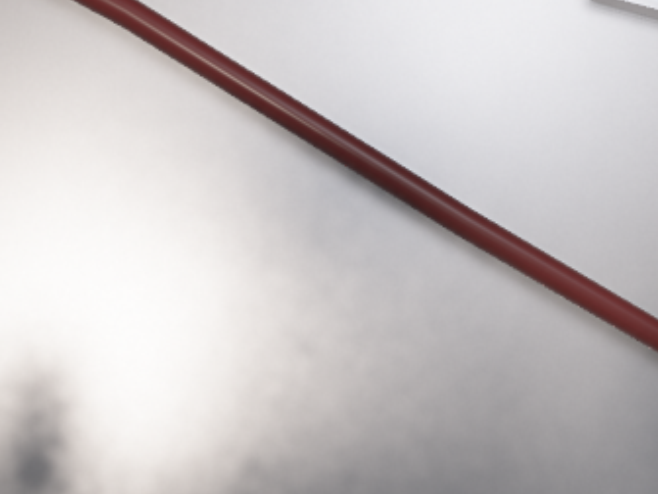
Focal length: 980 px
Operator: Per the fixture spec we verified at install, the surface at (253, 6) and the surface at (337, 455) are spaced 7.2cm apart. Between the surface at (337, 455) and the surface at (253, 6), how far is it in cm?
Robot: 7.2cm
